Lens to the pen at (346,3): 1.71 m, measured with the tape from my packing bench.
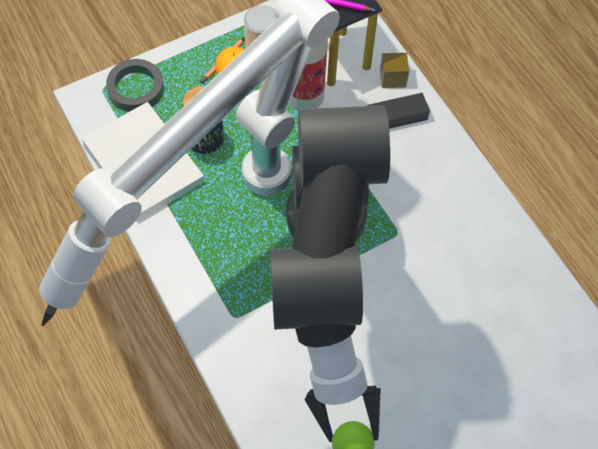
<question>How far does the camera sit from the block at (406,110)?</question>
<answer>That's 1.8 m.</answer>
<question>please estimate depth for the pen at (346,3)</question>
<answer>1.71 m.</answer>
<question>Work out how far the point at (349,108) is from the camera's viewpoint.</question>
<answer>The depth is 1.32 m.</answer>
